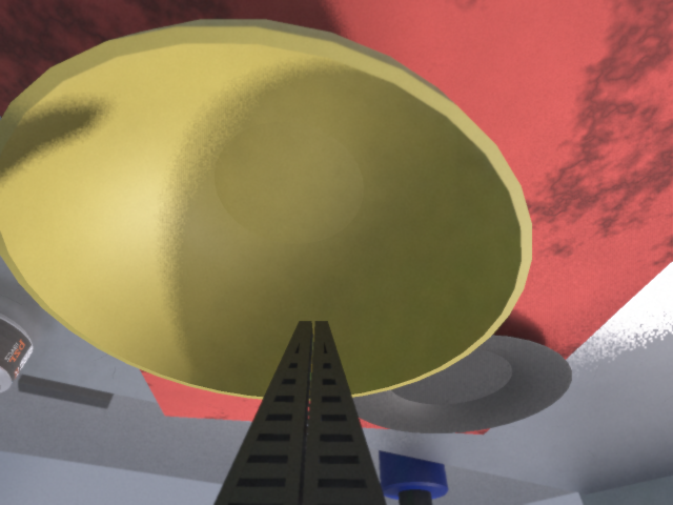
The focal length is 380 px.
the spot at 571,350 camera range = 28.1 cm.
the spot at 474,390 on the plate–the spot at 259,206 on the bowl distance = 24.9 cm.
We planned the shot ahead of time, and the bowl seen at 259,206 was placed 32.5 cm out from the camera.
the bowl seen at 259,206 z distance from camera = 32.5 cm.
